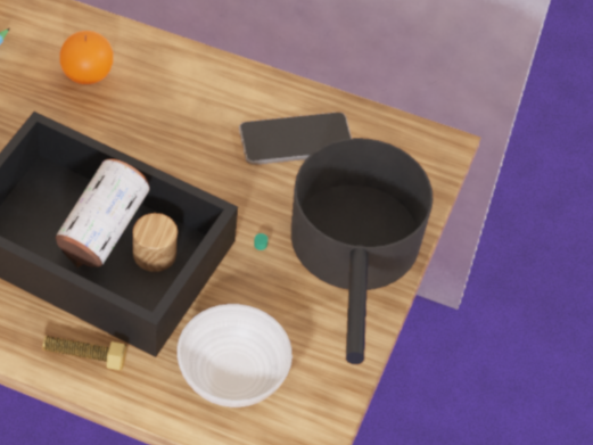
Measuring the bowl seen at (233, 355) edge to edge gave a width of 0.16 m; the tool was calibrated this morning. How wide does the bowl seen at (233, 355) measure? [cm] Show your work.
True size = 16.0 cm (from the question)
So the width is 16.0 cm.
